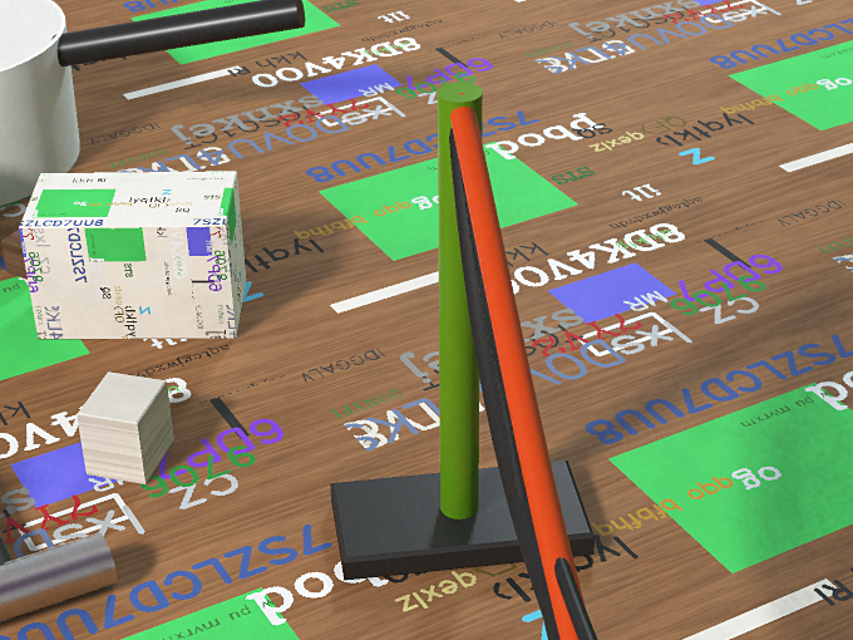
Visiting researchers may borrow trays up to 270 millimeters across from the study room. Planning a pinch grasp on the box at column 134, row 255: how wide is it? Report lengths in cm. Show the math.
Distance from the camera ≈ 100.5 cm
Opposite edges: (24, 257), (244, 254)
Apparent span = √((244 - 24)² + (257 - 254)²) = 220 px
Focal length ≈ 1700 px
Physical span = distance from the camera × apparent span / focal length = 100.5 × 220 / 1700 = 13.0 cm
